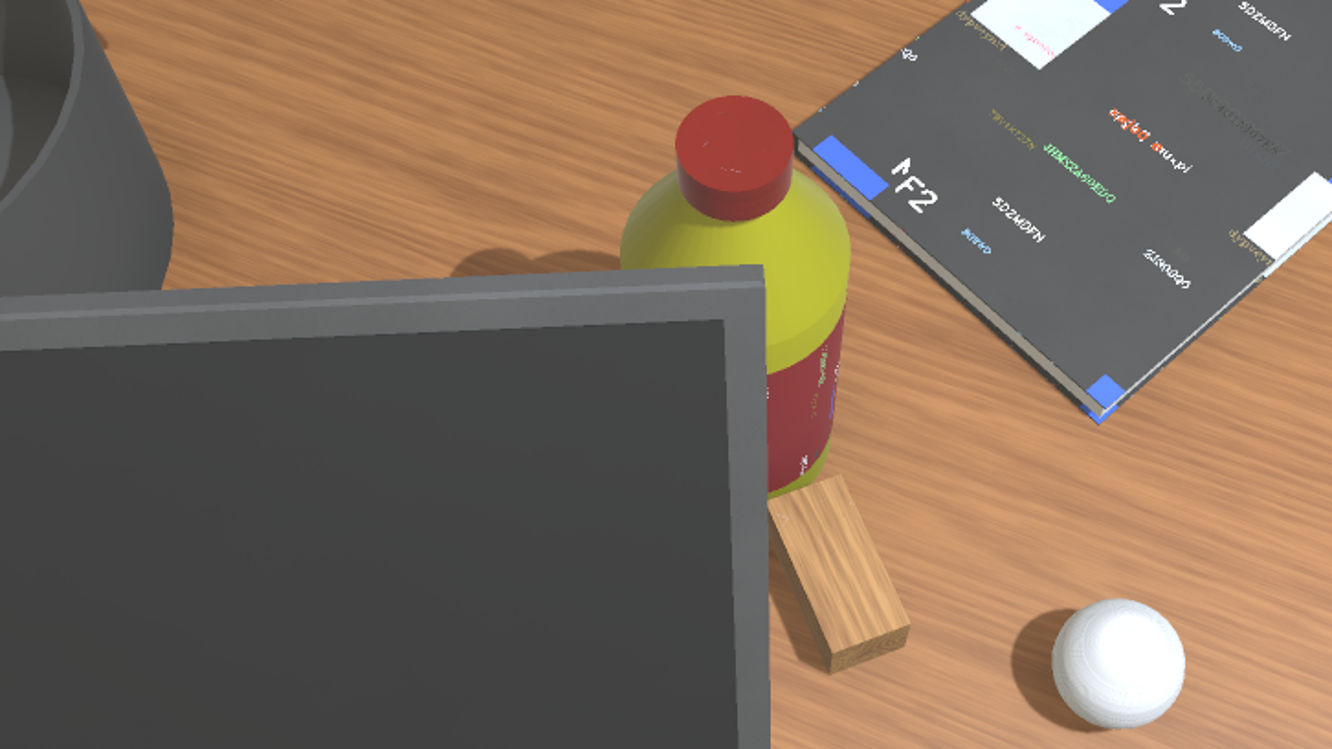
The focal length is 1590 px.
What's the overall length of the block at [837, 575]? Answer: 0.059 m, roughly.
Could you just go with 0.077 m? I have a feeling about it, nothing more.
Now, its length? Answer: I'd say 0.059 m.
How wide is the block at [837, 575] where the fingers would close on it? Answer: Around 0.03 m, I'd say.
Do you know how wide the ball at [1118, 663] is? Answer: 0.039 m or so.
